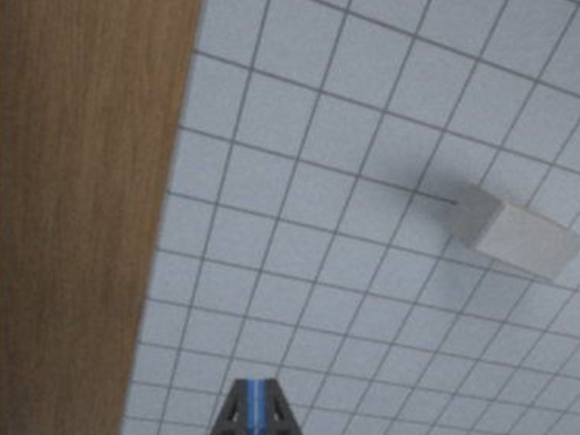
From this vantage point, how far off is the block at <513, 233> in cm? 17
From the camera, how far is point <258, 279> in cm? 19.3
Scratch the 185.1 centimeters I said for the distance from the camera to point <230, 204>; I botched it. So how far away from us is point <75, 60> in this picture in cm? 68.9
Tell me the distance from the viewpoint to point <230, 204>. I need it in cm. 17.6
